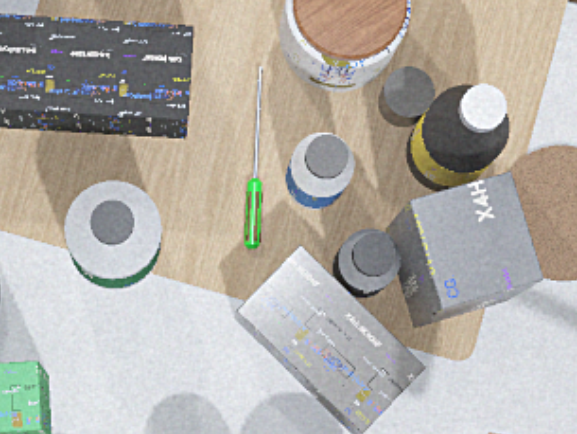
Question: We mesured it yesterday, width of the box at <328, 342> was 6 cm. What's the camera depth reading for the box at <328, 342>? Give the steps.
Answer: Physical size = 6.0 cm, as given
Edges: (295, 375), (362, 306)
Apparent size = sqrt((362 - 295)**2 + (375 - 306)**2) = 96 px
Focal length ~ 2590 px
Depth = focal length * physical size / apparent size = 2590 * 6.0 / 96 = 161.9 cm
